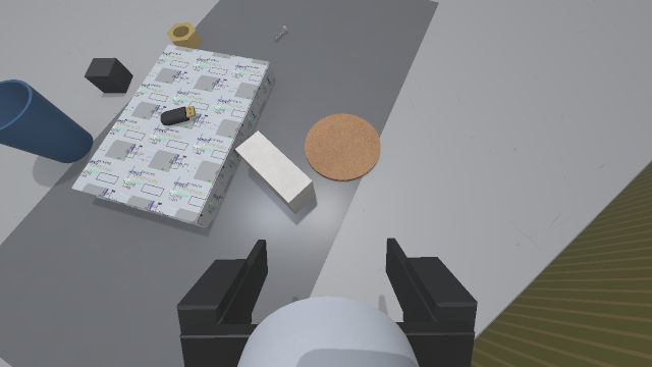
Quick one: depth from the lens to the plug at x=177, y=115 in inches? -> 11.6 inches
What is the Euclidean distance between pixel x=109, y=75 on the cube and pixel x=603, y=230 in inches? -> 35.9 inches
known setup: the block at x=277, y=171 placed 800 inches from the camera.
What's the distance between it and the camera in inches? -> I think there's been a mix-up: it looks like 10.2 inches, not 800 inches.
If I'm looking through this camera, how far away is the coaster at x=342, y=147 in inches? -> 12.3 inches
